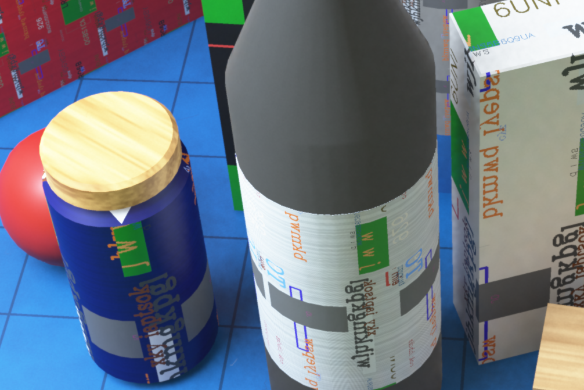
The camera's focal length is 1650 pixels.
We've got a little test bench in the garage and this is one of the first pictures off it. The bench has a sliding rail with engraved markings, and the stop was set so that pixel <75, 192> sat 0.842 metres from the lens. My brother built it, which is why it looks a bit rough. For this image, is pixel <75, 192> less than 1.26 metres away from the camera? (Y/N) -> Y
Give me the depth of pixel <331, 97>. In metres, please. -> That's 0.733 metres.
